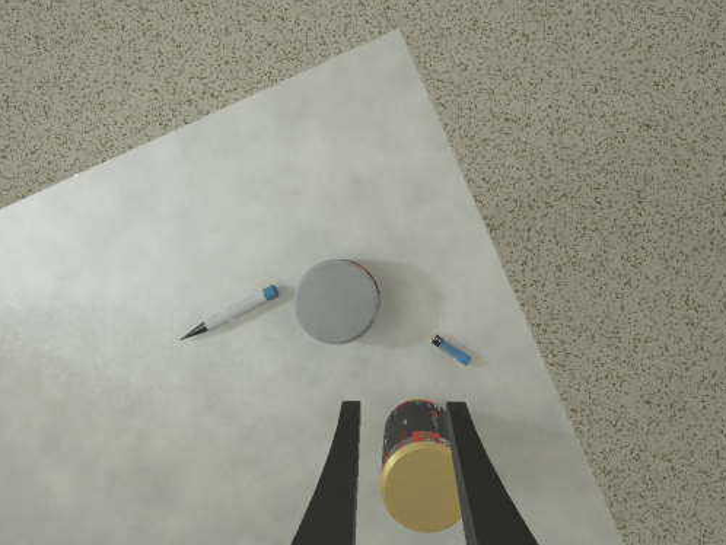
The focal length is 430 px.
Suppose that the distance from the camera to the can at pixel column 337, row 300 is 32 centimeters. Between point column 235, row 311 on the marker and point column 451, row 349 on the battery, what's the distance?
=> 17.1 centimeters
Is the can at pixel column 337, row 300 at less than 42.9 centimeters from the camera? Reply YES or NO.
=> YES
